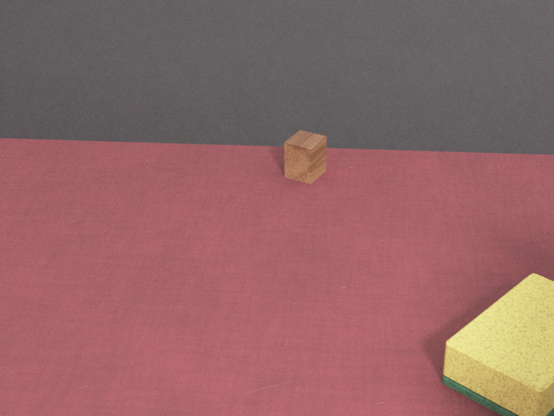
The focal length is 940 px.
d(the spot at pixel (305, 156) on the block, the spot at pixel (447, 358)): 281 mm
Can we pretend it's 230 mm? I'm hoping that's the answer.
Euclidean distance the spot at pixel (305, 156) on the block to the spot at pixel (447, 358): 281 mm
